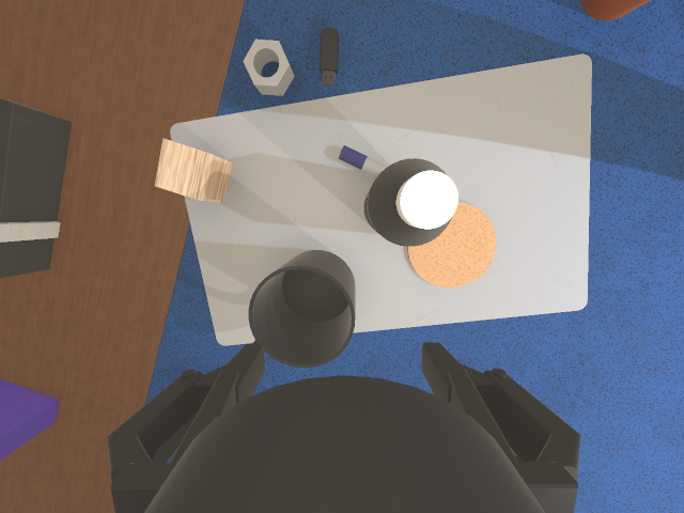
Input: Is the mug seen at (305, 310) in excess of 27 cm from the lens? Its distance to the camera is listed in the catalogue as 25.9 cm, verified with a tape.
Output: nope
